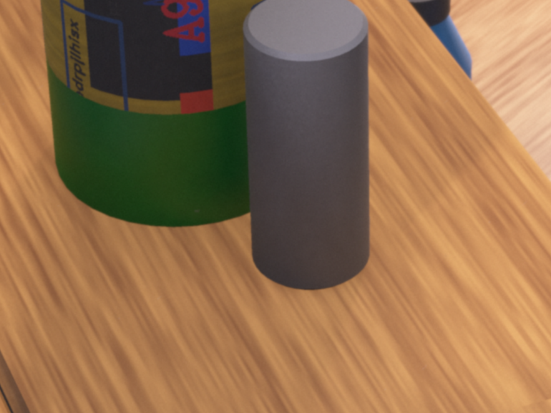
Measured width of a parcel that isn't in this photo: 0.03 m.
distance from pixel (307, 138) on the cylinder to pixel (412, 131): 0.1 m
